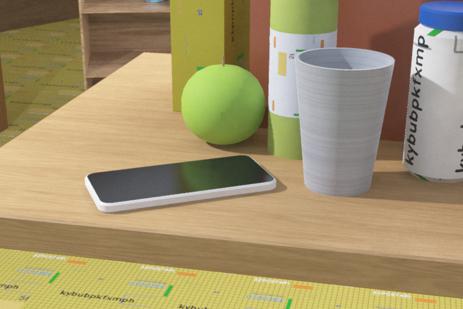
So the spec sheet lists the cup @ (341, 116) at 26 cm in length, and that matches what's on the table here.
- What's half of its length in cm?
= 13
